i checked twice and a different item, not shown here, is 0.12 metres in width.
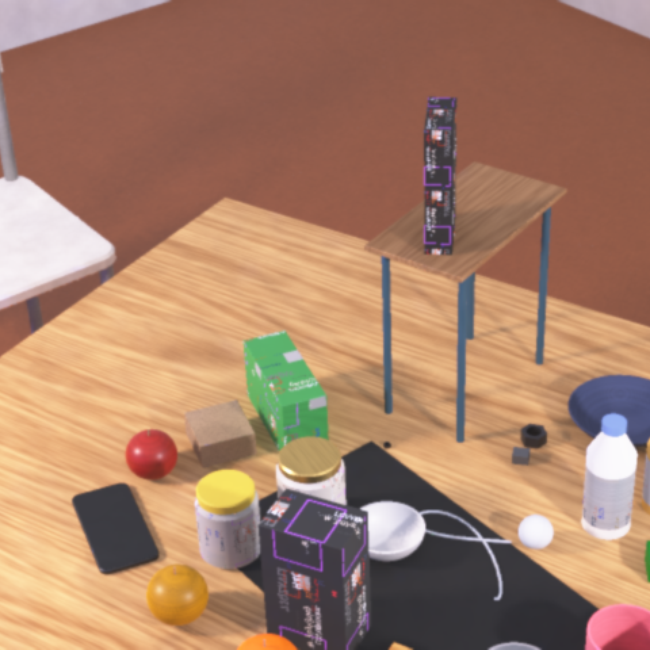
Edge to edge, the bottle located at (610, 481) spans 0.06 metres.
